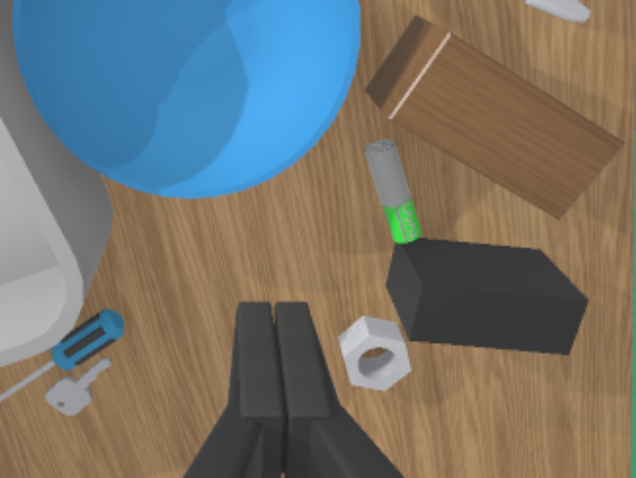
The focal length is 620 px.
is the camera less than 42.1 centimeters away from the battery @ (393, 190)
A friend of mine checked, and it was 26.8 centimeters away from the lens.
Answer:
yep
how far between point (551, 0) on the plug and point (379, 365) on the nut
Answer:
around 17.9 centimeters
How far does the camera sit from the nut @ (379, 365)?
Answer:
around 31.9 centimeters
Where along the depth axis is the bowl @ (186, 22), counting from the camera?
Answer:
around 23.2 centimeters
